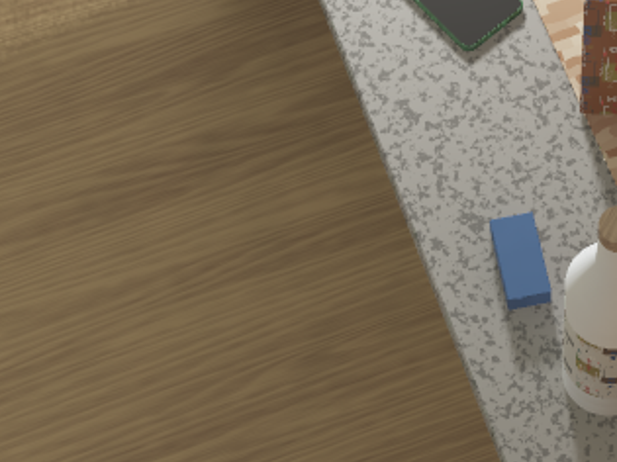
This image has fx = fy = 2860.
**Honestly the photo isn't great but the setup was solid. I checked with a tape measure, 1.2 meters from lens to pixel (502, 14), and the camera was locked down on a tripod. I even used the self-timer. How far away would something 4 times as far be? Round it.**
4.8 meters.

